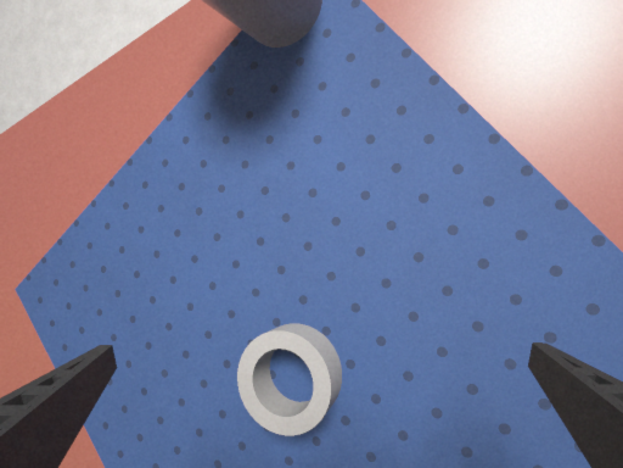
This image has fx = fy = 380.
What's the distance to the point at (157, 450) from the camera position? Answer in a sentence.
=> The camera is 22.9 centimetres from the point at (157, 450).
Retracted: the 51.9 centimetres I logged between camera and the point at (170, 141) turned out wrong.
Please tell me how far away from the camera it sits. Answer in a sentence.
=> I'd estimate 23.4 centimetres.
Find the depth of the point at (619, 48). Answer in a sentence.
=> The camera is 15.9 centimetres from the point at (619, 48).
